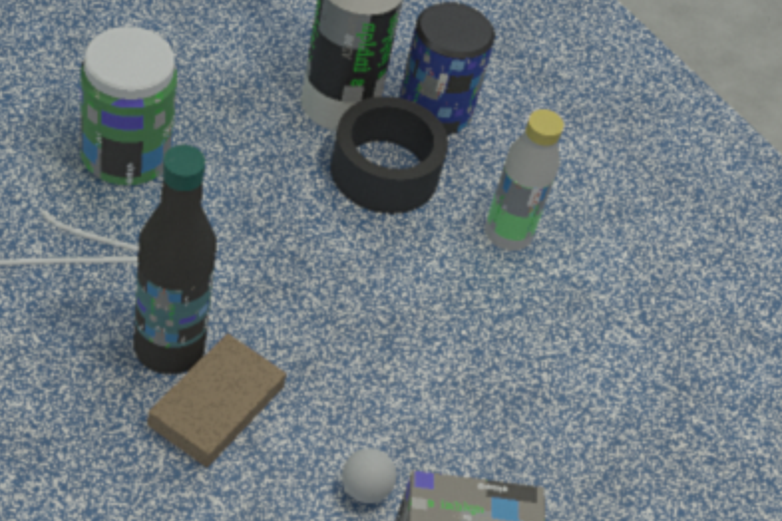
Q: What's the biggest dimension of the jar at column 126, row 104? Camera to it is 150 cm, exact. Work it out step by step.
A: Distance = 150.0 cm (your figure)
Edge pixels: (128, 26), (128, 183)
Size in the image = 183 − 26 = 157 px
Focal length ≈ 1550 px
Physical size = distance × size in the image ÷ focal length = 150.0 × 157 ÷ 1550 = 15.2 cm
